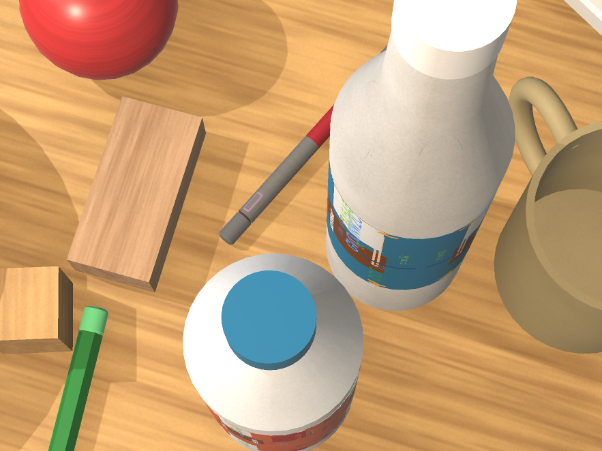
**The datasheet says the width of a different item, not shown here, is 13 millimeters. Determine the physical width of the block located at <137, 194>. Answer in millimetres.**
Probably around 39 millimeters.

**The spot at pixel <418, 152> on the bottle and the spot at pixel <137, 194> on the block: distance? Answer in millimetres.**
About 187 millimeters.

